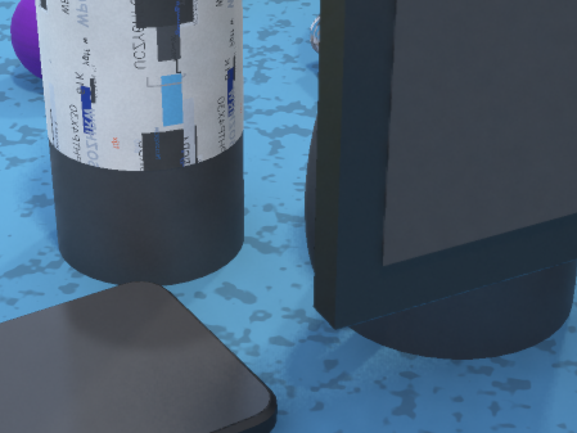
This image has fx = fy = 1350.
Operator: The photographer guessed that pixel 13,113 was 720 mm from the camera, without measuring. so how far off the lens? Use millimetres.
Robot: 516
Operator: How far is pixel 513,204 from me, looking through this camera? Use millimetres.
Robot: 244
